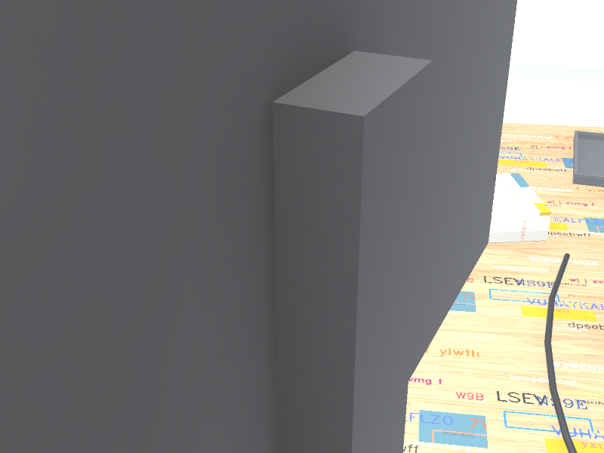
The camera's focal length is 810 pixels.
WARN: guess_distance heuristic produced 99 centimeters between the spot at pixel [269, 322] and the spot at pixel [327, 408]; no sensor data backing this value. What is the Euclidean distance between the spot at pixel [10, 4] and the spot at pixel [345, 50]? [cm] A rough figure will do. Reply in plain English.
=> Approximately 14 centimeters.
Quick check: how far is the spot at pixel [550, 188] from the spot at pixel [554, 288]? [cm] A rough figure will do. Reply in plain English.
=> They're about 21 centimeters apart.
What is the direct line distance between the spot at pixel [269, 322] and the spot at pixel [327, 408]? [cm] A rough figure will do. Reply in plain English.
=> 3 centimeters or so.
